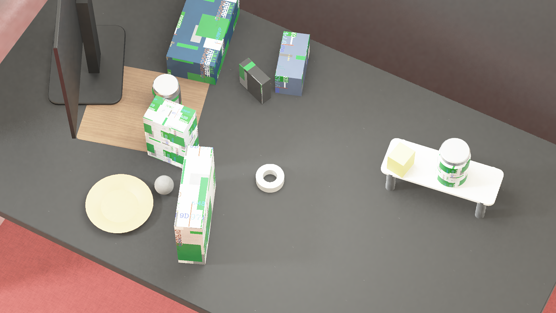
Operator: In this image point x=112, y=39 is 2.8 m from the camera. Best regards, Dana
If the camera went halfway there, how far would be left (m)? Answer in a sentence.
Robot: That comes to 1.4 m.
